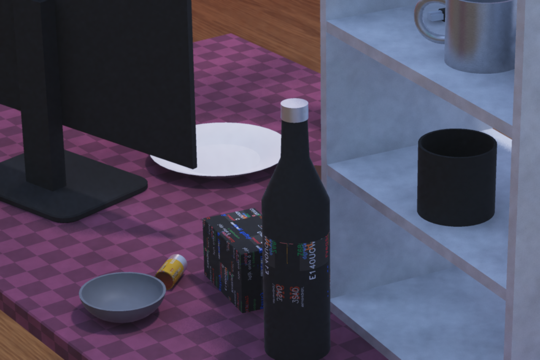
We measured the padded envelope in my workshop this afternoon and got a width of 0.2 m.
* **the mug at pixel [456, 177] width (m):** 0.08
